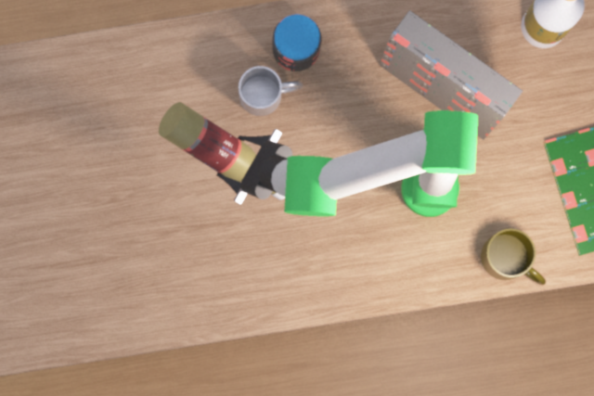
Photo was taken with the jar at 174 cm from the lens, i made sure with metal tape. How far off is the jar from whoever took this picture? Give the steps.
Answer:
Depth ≈ 174.0 cm (as stated)
No estimate is needed, so the answer is 174.0 cm.
